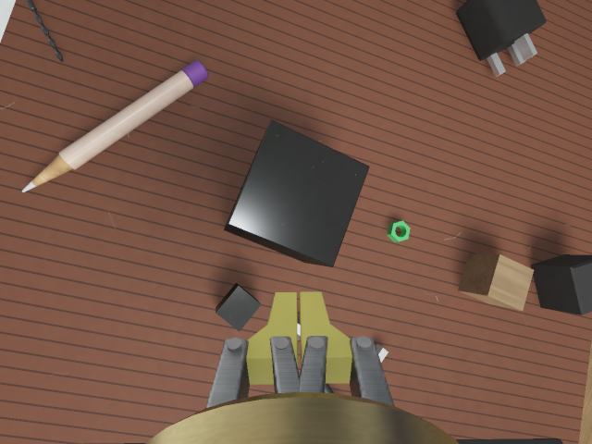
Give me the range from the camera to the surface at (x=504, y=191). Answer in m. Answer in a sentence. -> The surface at (x=504, y=191) sits about 0.27 m away.
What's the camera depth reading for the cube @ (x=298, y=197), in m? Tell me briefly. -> 0.174 m or so.
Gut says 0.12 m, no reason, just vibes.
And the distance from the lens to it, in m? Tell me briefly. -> Estimated at 0.174 m.
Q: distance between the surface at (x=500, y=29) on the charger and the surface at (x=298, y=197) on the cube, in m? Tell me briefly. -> 0.197 m or so.
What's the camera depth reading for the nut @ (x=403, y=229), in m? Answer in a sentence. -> That's 0.244 m.
